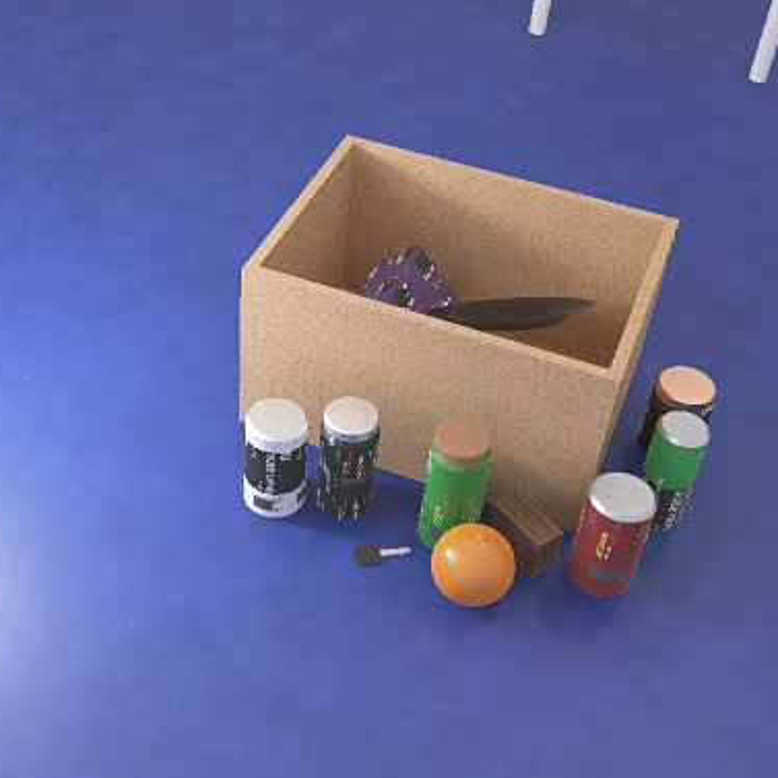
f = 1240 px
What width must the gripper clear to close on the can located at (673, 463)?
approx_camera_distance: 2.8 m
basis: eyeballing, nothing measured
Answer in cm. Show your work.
Depth ≈ 128.1 cm
Opposite edges: (644, 462), (695, 479)
Apparent size = √((695 − 644)² + (479 − 462)²) = 54 px
Physical size = depth × apparent size ÷ focal length = 128.1 × 54 ÷ 1240 = 5.6 cm
